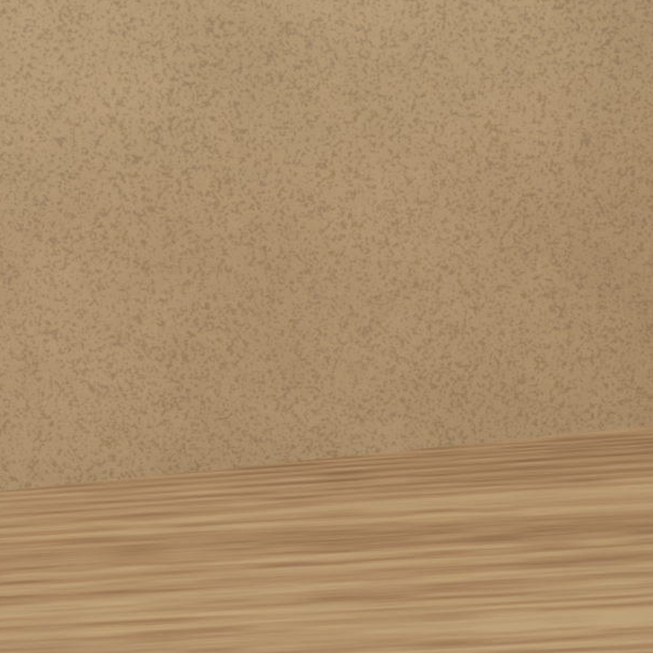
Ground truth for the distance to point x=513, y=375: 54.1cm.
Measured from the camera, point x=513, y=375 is 54.1cm away.
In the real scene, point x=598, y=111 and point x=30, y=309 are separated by 20.3cm, point to point.
